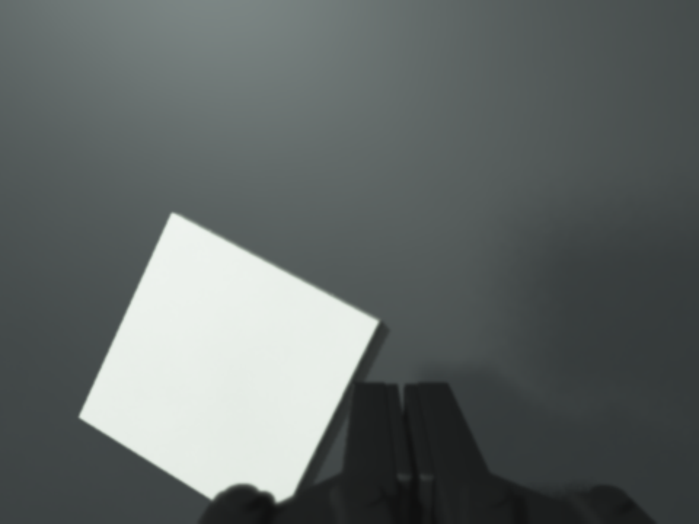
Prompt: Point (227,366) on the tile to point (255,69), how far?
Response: 76 mm

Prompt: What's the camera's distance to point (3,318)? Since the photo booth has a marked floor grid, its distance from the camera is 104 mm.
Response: 104 mm

